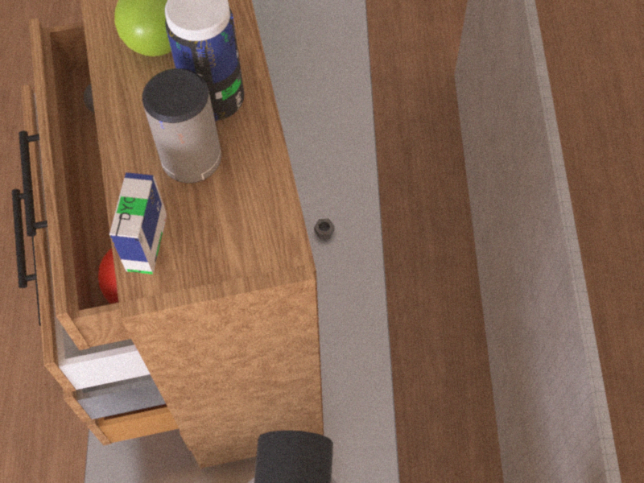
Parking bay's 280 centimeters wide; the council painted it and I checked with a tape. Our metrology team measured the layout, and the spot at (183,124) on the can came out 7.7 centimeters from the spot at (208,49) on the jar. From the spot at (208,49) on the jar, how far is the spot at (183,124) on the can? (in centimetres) 7.7 cm.
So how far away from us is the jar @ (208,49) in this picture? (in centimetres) 85.3 cm.
